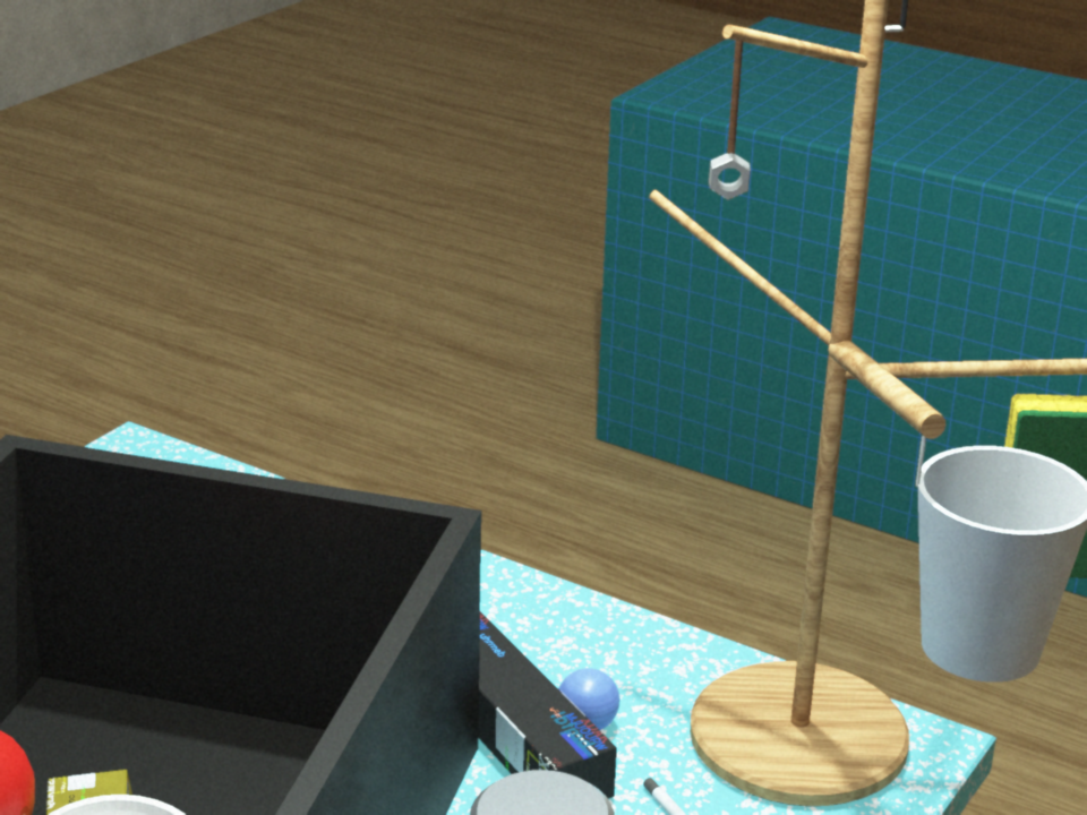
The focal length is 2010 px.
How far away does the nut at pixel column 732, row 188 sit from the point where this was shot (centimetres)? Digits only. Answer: 101.7
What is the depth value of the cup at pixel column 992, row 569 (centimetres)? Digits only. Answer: 102.1
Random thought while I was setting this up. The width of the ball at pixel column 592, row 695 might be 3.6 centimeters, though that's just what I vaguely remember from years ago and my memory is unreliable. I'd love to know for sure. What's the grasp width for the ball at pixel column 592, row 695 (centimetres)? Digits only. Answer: 3.7
